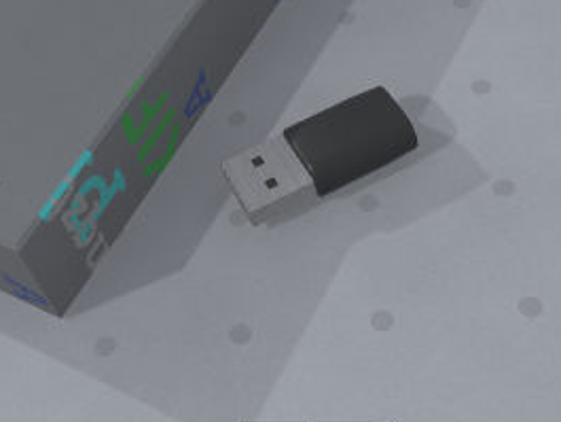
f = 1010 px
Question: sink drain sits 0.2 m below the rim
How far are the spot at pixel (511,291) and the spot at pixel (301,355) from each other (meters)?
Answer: 0.033

